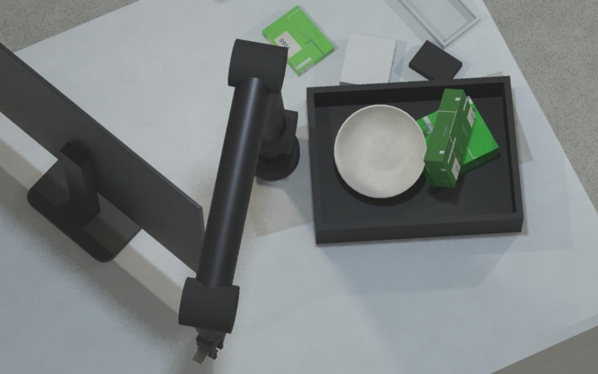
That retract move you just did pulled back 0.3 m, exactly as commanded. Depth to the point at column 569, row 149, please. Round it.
Estimated at 6.3 m.
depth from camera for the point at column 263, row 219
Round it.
5.4 m, roughly.
